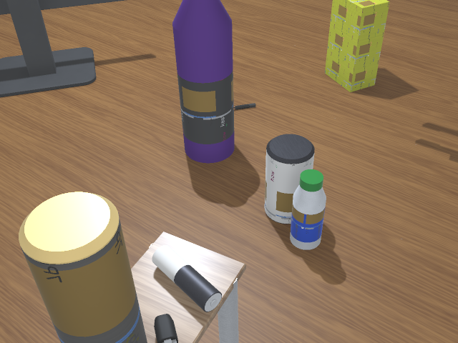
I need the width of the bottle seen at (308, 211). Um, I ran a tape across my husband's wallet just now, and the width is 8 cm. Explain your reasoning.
Depth ≈ 67.7 cm
Opposite edges: (292, 208), (324, 210)
Apparent span = sqrt((324 - 292)^2 + (210 - 208)^2) = 32 px
Focal length ≈ 510 px
True span = depth * apparent span / focal length = 67.7 * 32 / 510 = 4.2 cm
